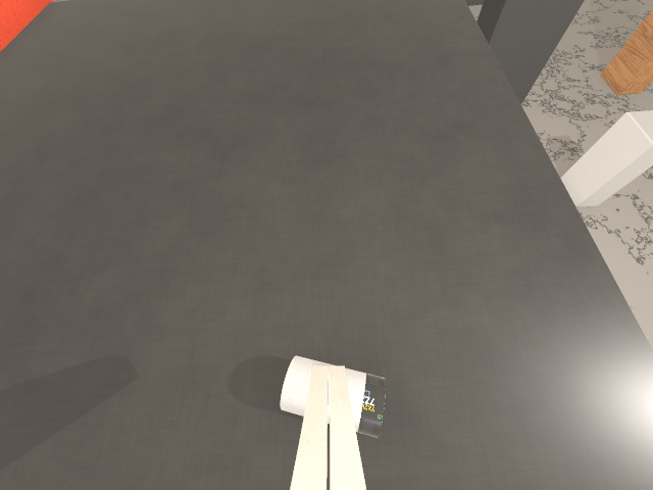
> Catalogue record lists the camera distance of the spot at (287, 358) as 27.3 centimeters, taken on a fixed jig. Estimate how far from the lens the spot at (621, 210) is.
Depth: 167.2 centimeters.
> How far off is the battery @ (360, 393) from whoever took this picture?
The camera is 21.5 centimeters from the battery @ (360, 393).
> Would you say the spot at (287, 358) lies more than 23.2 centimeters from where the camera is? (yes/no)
Yes.
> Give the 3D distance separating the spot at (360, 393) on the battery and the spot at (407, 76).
It comes to 50.1 centimeters.
